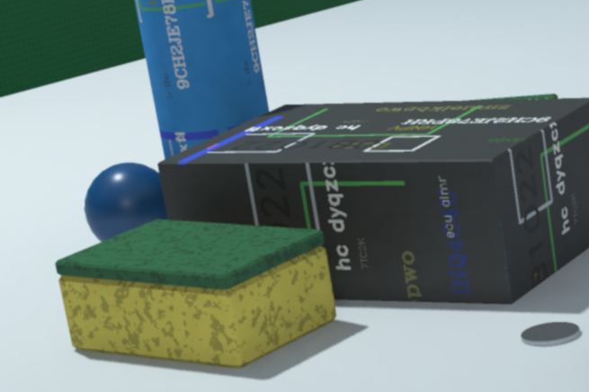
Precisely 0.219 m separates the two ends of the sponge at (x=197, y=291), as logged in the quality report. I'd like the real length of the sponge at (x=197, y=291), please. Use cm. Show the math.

True size = 21.9 cm (your figure)
Answer: 21.9 cm
